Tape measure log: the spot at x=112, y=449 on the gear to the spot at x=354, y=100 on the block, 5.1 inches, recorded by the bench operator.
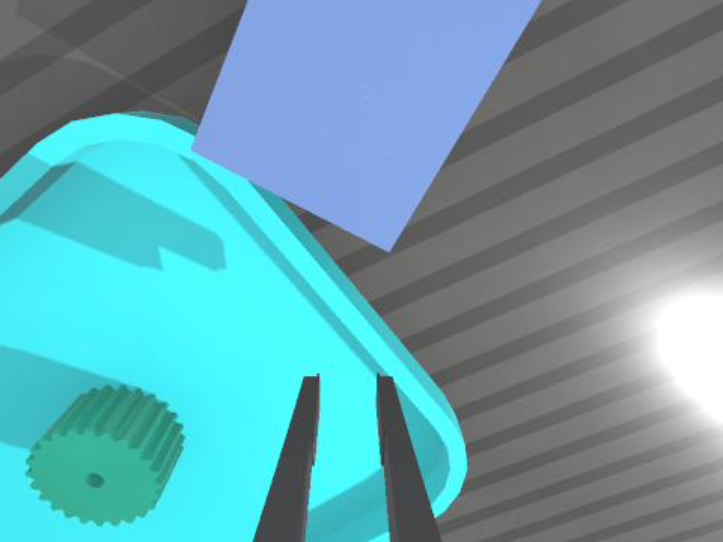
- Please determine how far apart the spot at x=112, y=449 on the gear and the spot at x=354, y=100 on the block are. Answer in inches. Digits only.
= 5.1
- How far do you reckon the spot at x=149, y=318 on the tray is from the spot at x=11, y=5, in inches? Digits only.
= 3.7
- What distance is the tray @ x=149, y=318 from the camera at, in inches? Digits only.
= 5.7
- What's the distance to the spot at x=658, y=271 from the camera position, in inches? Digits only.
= 5.8
